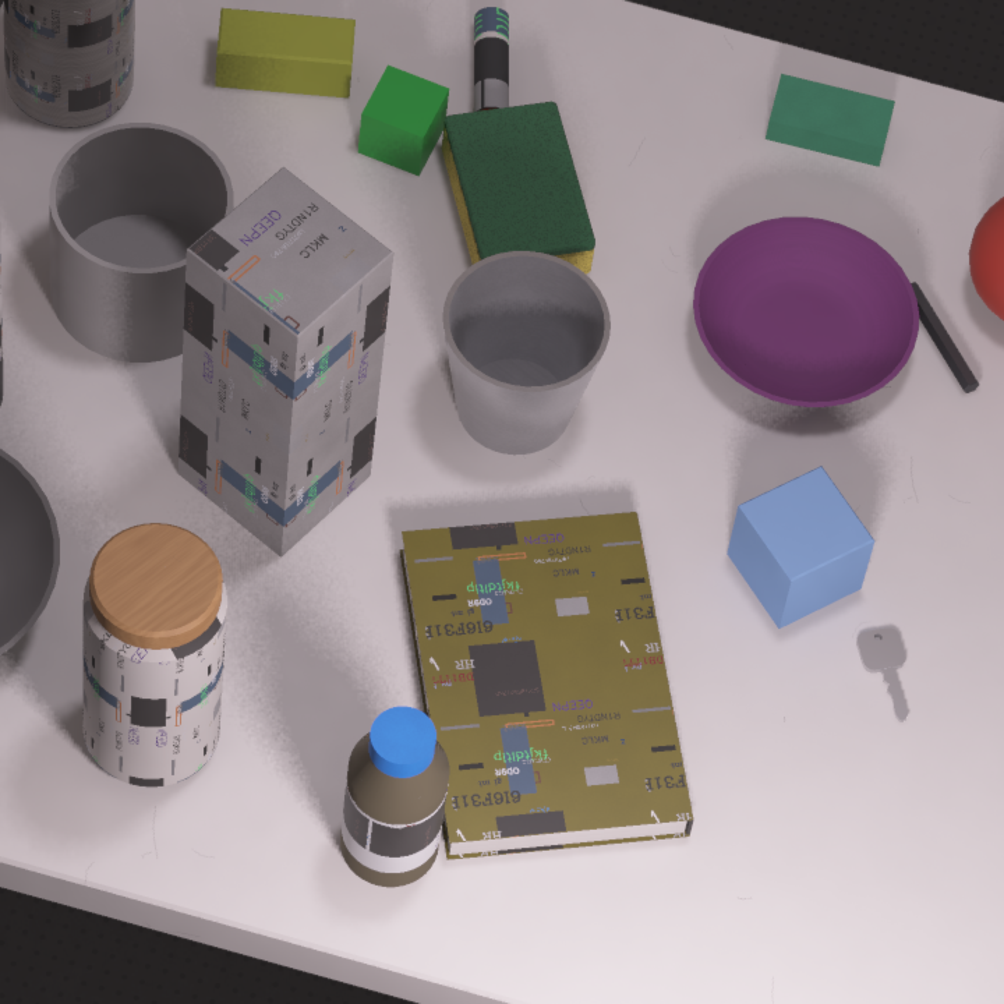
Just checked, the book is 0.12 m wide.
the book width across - 0.12 m
